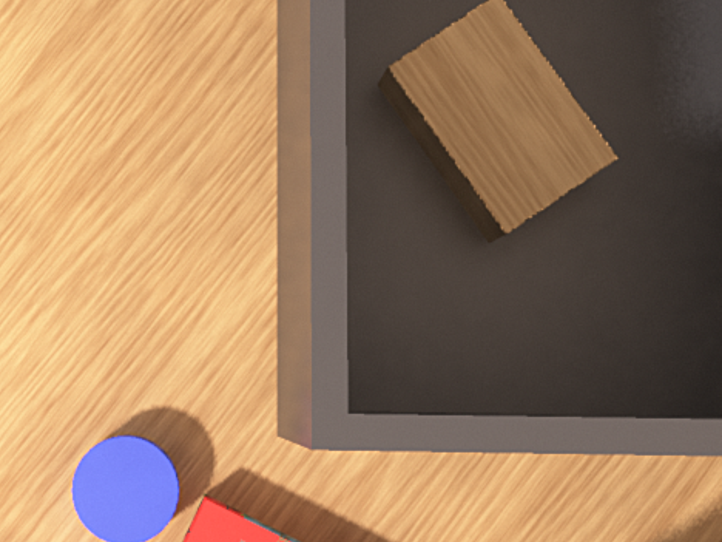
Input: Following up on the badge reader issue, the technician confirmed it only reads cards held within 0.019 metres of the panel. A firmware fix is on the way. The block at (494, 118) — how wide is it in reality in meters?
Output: 0.059 metres
